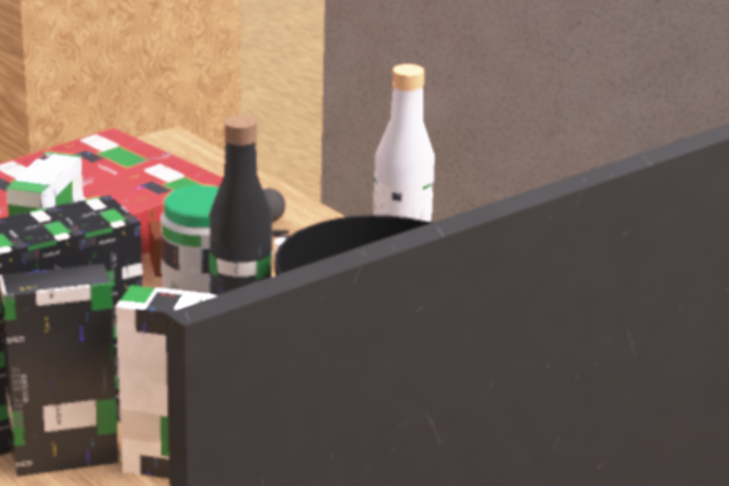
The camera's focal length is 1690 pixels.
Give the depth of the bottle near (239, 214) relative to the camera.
Approximately 157 cm.

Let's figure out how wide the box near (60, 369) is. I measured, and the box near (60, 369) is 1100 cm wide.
Roughly 9 cm. The 1100 cm figure must have the wrong number or unit.

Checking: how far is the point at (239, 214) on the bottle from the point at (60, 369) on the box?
The distance is about 26 cm.

